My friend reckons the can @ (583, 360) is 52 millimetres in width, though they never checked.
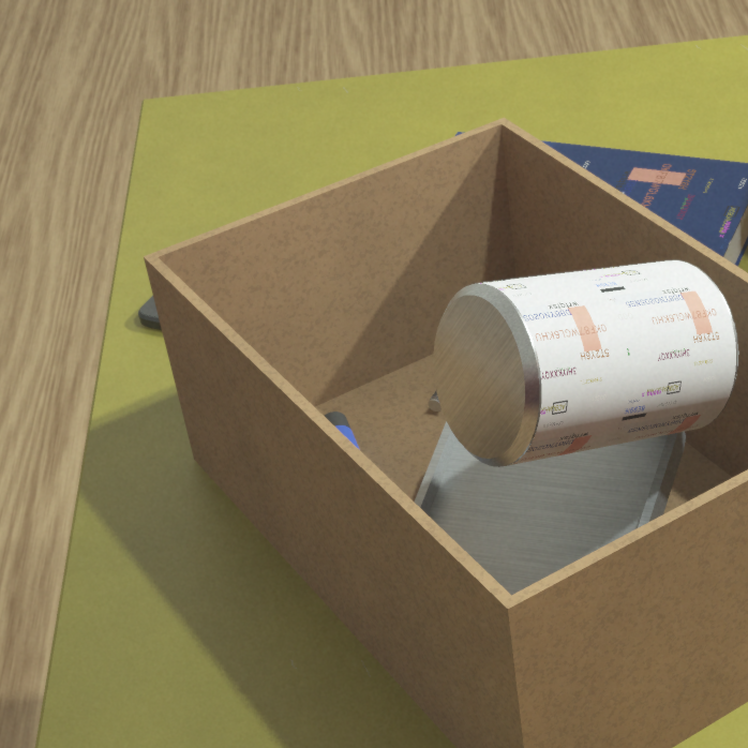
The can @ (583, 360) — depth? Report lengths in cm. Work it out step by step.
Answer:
Actual size ≈ 7.2 cm
Edge pixels: (569, 272), (602, 445)
Apparent size = √((602 − 569)² + (445 − 272)²) = 176 px
Focal length ≈ 1750 px
Distance = focal length × actual size ÷ apparent size = 1750 × 7.2 ÷ 176 = 71.6 cm
